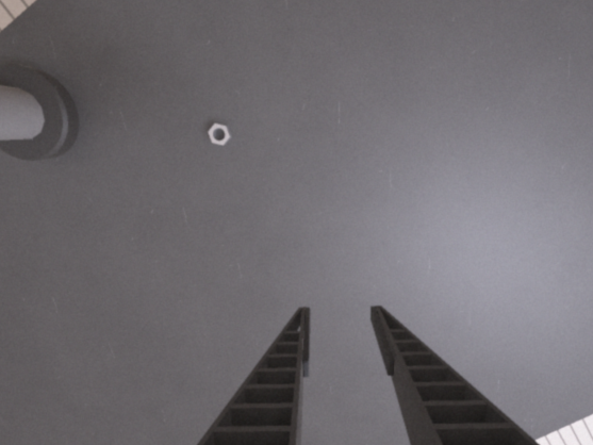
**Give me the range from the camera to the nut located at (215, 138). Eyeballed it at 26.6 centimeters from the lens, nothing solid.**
35.7 centimeters

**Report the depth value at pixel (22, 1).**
101.8 centimeters

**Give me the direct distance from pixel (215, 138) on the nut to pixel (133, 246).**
16.1 centimeters

